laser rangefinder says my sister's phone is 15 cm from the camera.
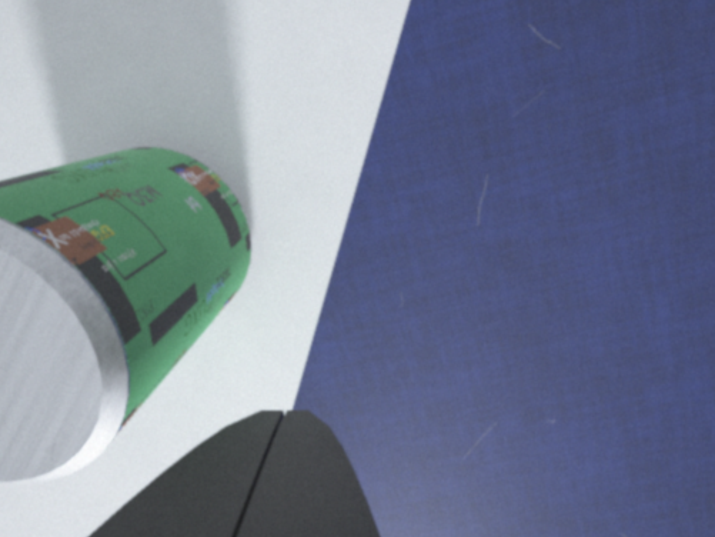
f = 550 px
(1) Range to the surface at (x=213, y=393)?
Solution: It's roughly 25.9 cm from the lens.
